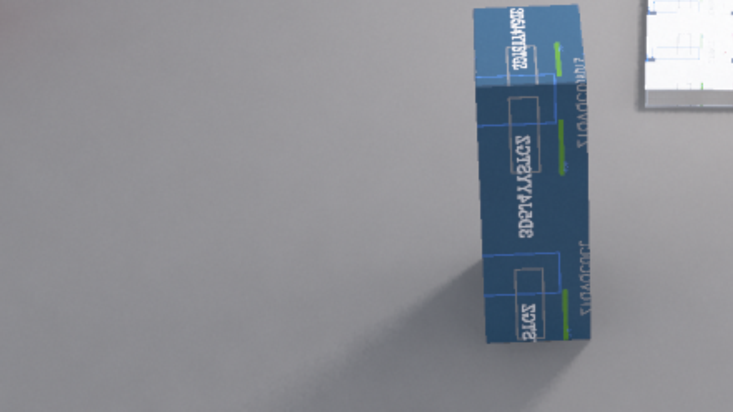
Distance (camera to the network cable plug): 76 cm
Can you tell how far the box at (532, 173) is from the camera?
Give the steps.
Physical size ≈ 5.8 cm
Endpoints: (480, 175), (588, 172)
Size in pixels = √((588 − 480)² + (175 − 172)²) = 108 px
Focal length ≈ 2520 px
Depth = focal length × physical size / size in pixels = 2520 × 5.8 / 108 = 135.3 cm
